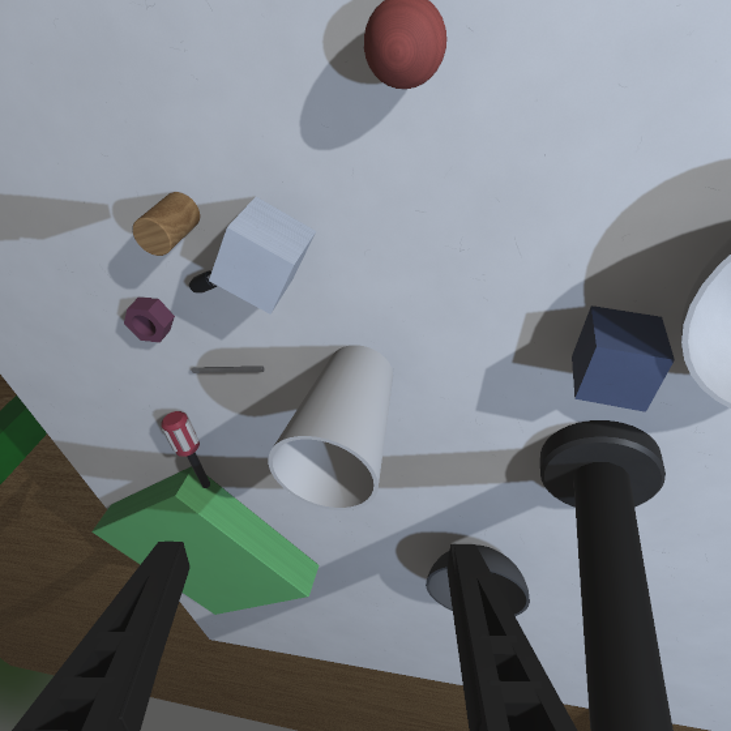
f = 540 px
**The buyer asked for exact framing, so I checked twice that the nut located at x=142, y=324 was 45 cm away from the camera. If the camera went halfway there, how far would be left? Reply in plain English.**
That would be 22.5 cm.

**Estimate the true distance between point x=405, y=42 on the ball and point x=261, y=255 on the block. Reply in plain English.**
The distance from point x=405, y=42 on the ball to point x=261, y=255 on the block is 14.3 cm.

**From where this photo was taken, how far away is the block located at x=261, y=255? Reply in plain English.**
In camera coordinates, the block located at x=261, y=255 has a depth of 33.1 cm.

